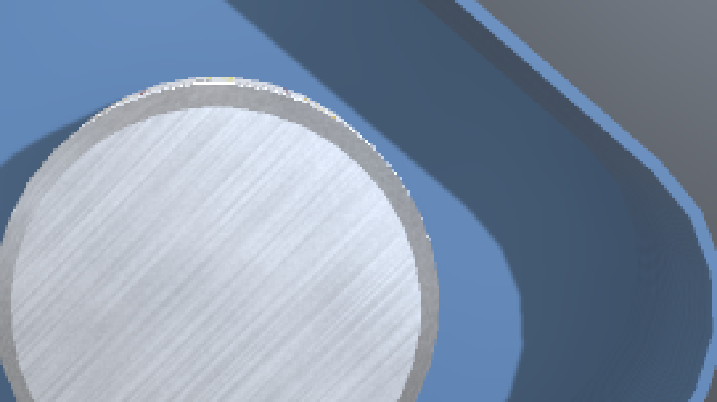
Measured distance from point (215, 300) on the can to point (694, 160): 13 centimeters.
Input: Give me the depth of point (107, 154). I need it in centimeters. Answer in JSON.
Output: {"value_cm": 30.2}
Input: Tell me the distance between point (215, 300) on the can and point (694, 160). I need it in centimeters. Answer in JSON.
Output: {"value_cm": 13}
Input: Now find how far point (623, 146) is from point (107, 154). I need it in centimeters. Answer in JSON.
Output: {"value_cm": 11}
